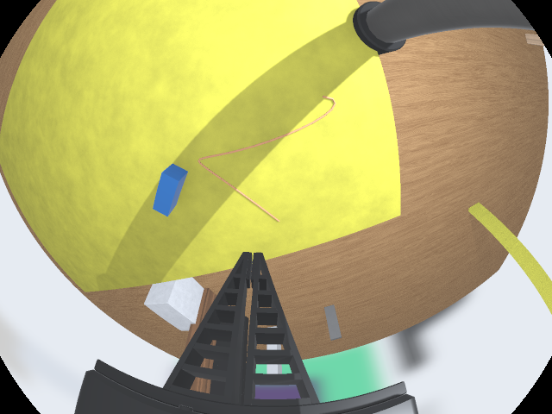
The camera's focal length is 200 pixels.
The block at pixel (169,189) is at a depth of 282 mm.
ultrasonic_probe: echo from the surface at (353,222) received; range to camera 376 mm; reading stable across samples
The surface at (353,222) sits 376 mm from the camera.
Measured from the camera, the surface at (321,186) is 333 mm away.
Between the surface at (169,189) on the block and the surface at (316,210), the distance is 262 mm.
